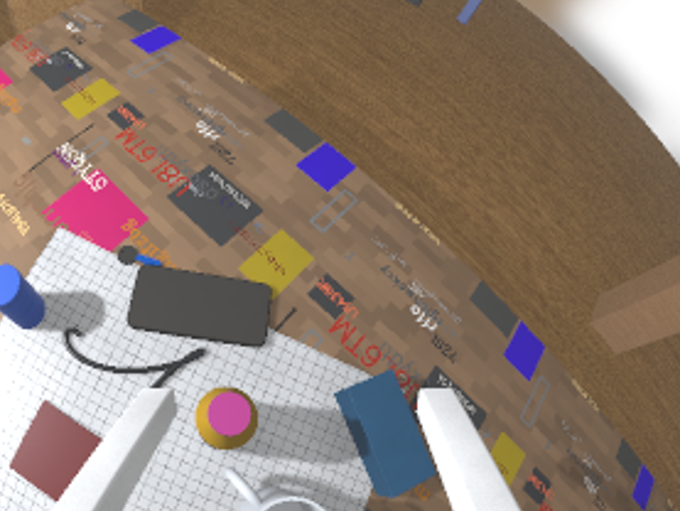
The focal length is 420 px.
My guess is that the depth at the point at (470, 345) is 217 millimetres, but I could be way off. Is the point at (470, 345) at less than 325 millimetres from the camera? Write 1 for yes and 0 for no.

0

